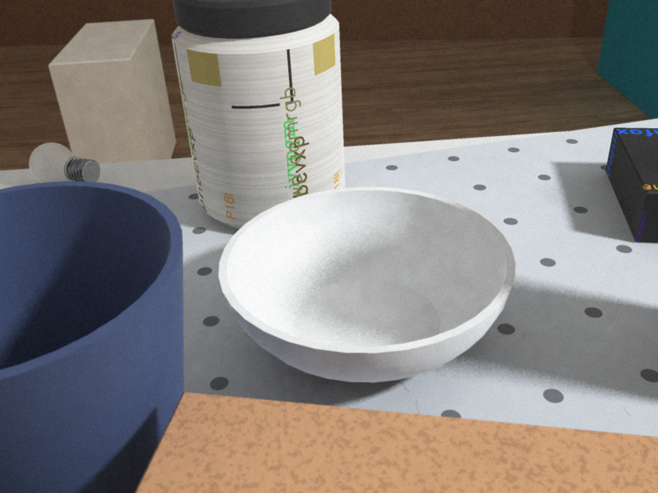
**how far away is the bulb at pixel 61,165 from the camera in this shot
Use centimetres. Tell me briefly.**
Around 38.2 cm.

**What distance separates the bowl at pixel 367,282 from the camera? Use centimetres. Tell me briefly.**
Somewhere near 29.6 cm.

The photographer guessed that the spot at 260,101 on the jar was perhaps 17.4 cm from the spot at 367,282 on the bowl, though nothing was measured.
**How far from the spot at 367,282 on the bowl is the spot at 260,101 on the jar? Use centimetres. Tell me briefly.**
Around 9.2 cm.

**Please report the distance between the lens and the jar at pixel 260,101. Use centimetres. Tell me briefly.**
I'd estimate 30 cm.

